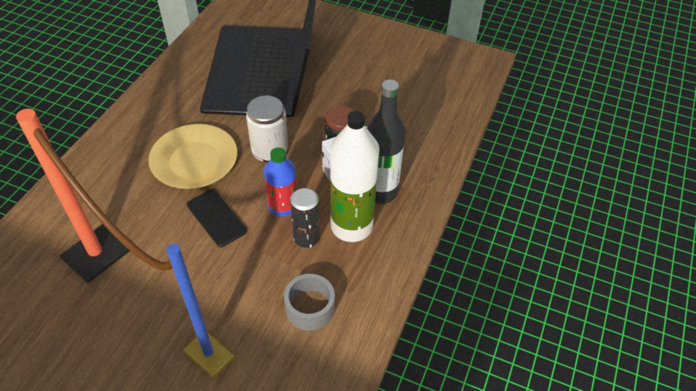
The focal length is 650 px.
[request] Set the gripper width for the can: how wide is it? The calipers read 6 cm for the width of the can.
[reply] 6 cm
